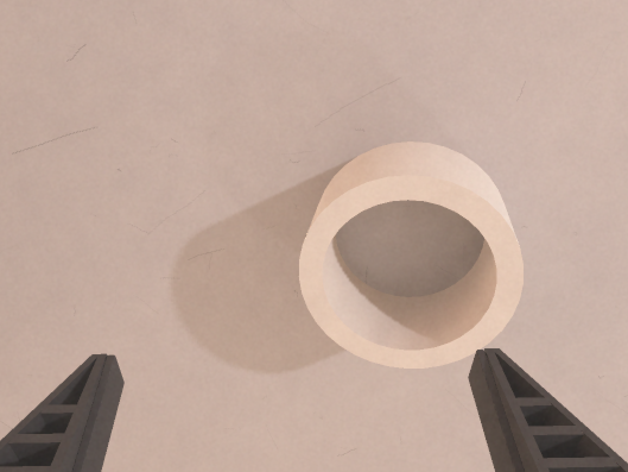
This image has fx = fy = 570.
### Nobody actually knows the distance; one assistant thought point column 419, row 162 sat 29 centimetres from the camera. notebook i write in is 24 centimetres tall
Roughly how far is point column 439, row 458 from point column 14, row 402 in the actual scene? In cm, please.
~30 centimetres.

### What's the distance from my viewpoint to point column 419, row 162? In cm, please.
~25 centimetres.

